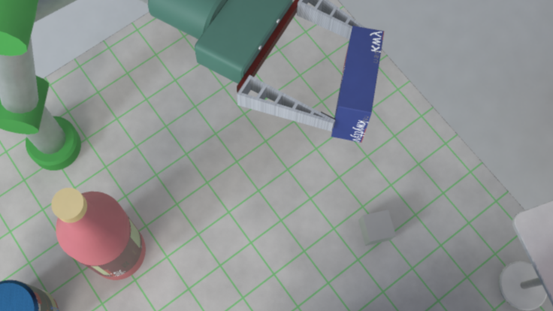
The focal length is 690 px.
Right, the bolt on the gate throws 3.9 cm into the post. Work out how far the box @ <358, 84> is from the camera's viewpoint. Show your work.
Actual size ≈ 2.9 cm
Opposite edges: (341, 81), (375, 87)
Size in pixels = √((375 − 341)² + (87 − 81)²) = 35 px
Depth = focal length × actual size / size in pixels = 690 × 2.9 / 35 = 57.2 cm
